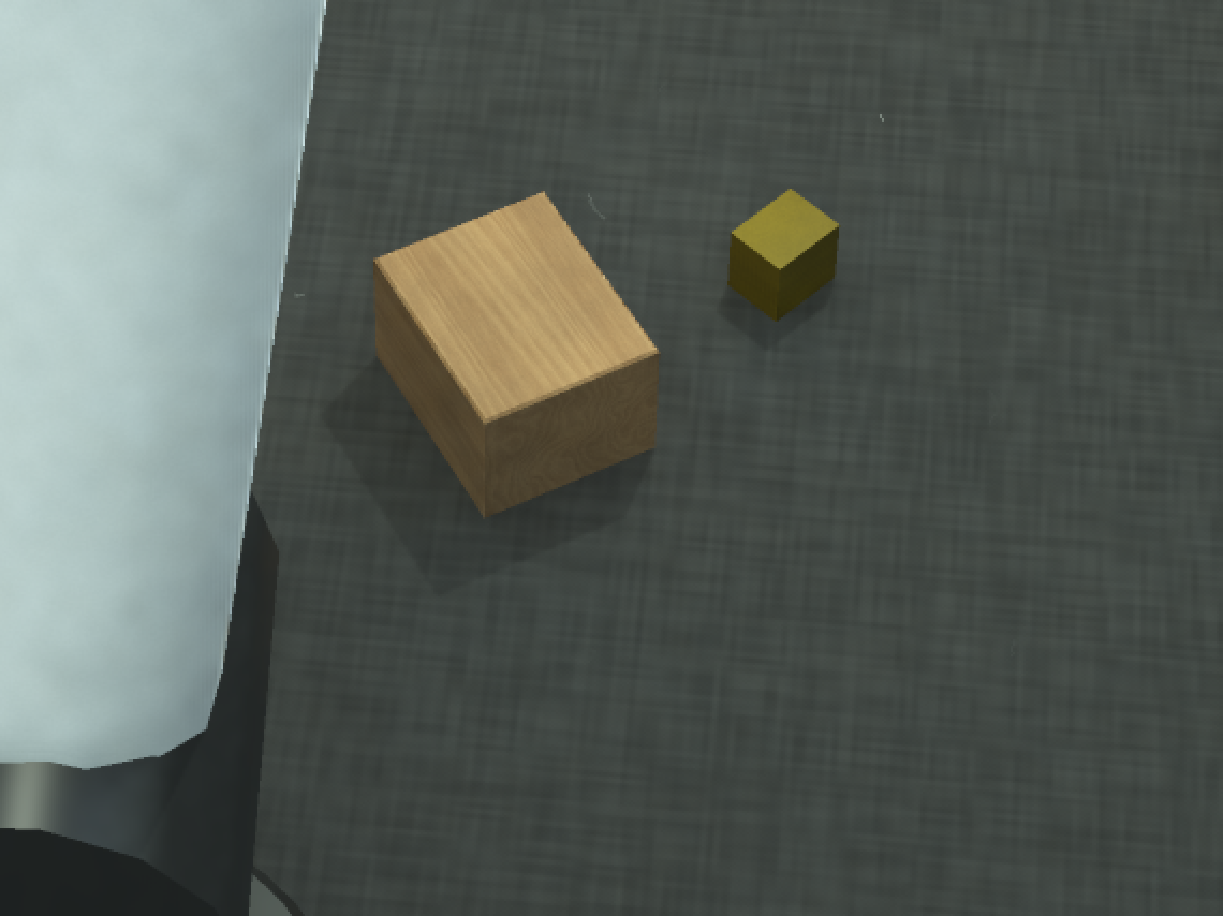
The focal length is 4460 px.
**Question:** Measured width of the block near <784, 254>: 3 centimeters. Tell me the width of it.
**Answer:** 3 centimeters wide.

